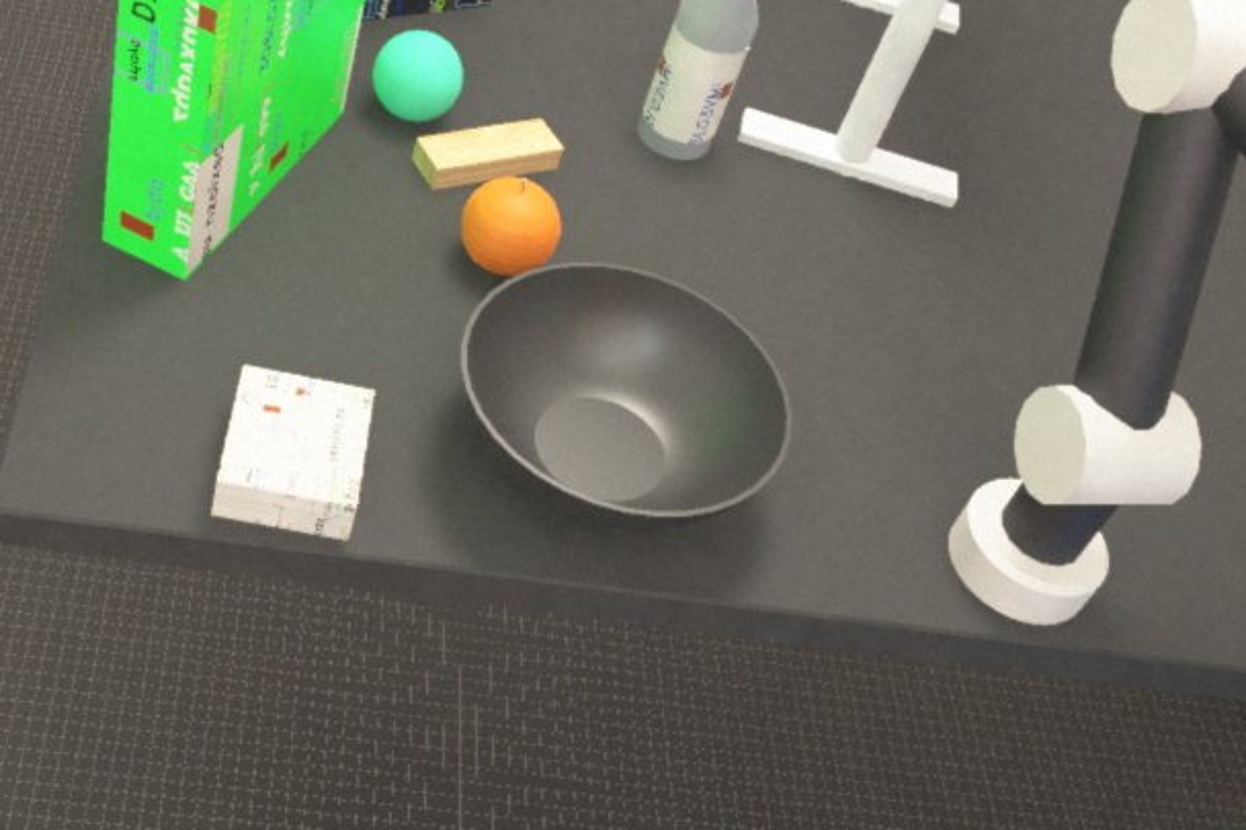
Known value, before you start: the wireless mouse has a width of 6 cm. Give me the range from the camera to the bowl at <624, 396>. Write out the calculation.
Actual size ≈ 18.0 cm
Endpoints: (468, 396), (787, 396)
Size in pixels = 787 − 468 = 319 px
Focal length ≈ 1640 px
Depth = focal length × actual size / size in pixels = 1640 × 18.0 / 319 = 92.5 cm
